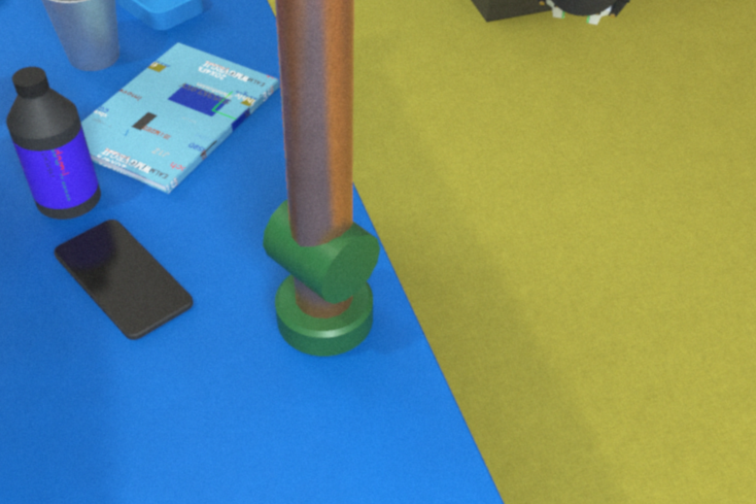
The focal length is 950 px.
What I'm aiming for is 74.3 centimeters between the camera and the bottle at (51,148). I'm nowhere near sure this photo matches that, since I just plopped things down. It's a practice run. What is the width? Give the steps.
Depth ≈ 90.1 cm
Edge pixels: (18, 153), (82, 131)
Size in the image = √((82 − 18)² + (153 − 131)²) = 68 px
Physical size = depth × size in the image / focal length = 90.1 × 68 / 950 = 6.4 cm
